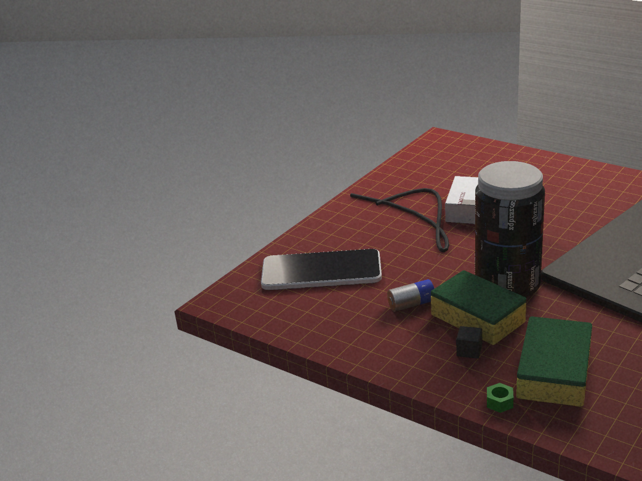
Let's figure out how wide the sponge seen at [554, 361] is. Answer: I'd estimate 6.6 cm.
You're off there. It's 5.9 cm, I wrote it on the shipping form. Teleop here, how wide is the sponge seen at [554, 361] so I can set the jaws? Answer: The answer is 5.9 cm.
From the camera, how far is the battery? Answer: It's 93.5 cm away.
